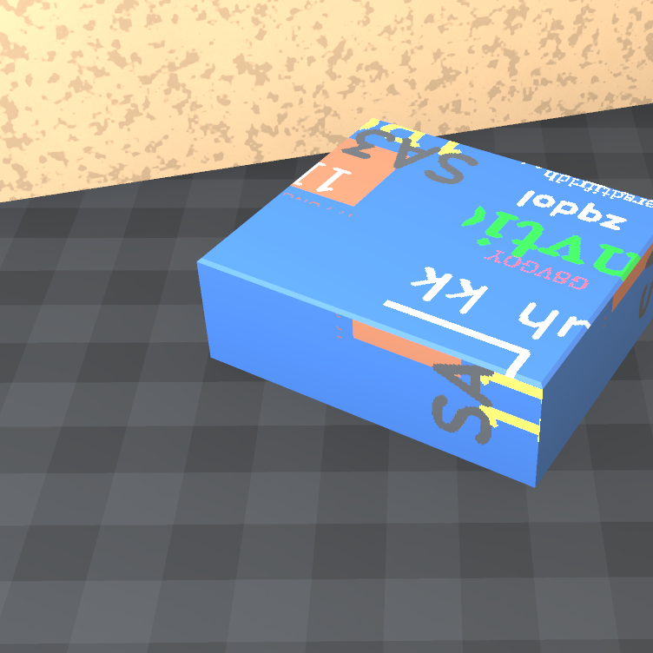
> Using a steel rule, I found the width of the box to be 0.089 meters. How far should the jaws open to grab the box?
0.089 meters.
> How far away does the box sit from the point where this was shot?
0.257 meters.
